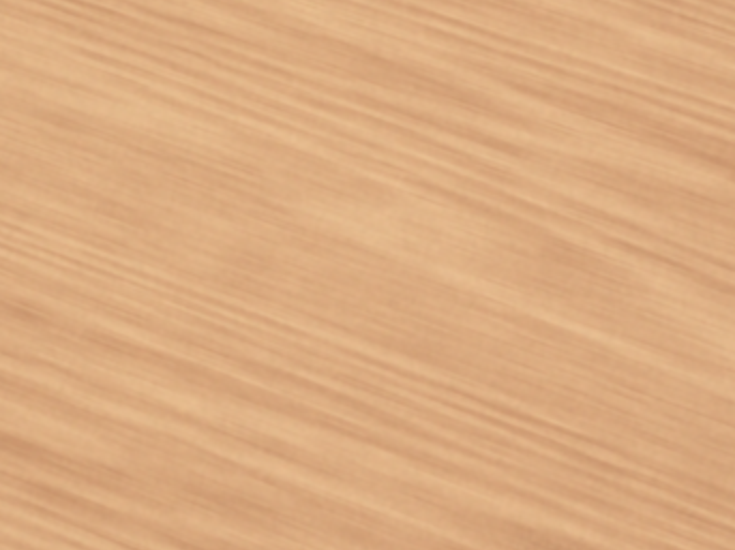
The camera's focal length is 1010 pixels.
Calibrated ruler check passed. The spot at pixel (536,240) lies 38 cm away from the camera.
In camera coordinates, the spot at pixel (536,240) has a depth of 38 cm.
